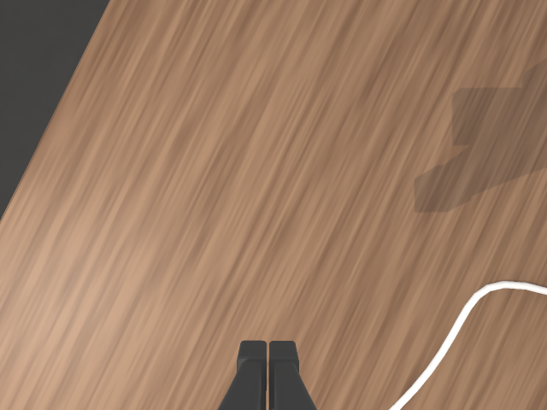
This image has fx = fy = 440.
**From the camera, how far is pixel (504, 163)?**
Around 0.3 m

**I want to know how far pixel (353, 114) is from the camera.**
Around 0.291 m

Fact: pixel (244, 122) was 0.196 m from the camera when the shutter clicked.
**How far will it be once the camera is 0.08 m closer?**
0.116 m

